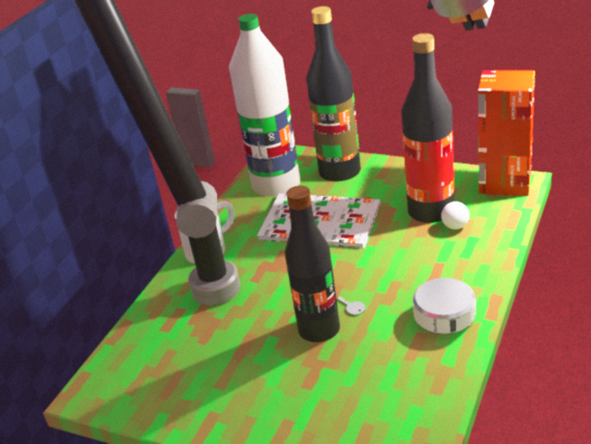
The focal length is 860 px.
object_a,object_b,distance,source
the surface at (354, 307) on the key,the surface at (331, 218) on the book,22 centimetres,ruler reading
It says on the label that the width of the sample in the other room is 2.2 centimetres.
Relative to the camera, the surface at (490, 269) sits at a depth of 128.6 centimetres.
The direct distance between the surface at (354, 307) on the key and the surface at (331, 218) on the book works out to 22 centimetres.
